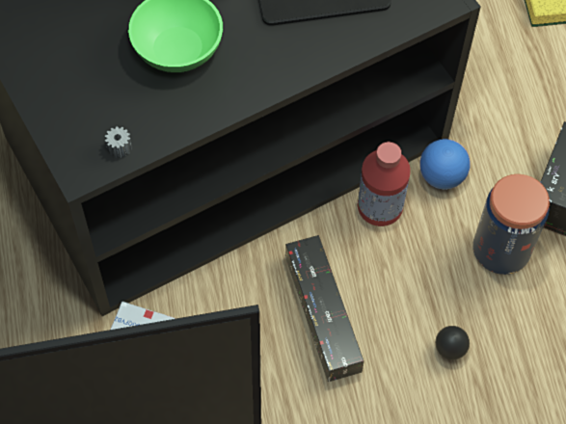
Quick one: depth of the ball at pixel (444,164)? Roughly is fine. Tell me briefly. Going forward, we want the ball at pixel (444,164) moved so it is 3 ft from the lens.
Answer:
Estimated at 5 ft.
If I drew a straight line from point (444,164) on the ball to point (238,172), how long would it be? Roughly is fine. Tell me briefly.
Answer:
Roughly 1 ft in a straight line.
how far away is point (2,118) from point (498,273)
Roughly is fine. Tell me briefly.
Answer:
Around 2 ft.
